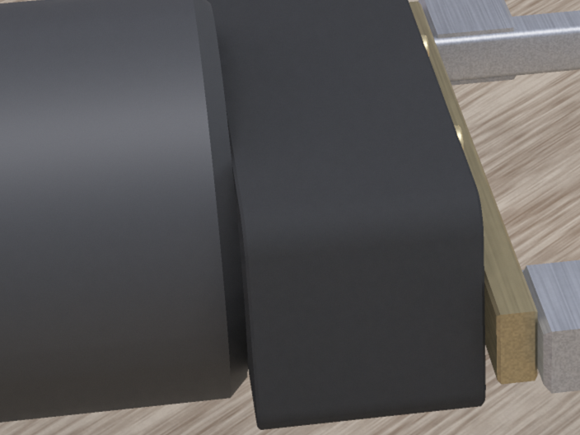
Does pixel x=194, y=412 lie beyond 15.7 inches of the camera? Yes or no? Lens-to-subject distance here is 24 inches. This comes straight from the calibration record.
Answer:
yes
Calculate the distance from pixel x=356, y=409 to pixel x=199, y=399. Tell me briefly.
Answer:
It comes to 1.5 inches.
